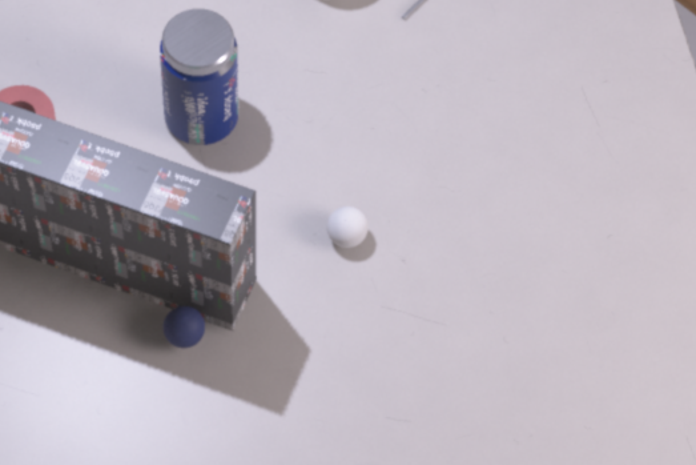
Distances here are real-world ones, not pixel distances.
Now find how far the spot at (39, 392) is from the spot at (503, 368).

It's about 0.44 m.

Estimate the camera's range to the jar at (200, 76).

The depth is 2.27 m.

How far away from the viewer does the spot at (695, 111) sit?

The depth is 2.42 m.

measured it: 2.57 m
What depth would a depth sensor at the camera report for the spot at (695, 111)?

2.57 m from the camera.

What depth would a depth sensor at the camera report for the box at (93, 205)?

That's 2.3 m.

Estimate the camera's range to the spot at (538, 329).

It's 2.44 m away.

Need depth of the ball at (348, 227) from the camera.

The camera is 2.44 m from the ball at (348, 227).

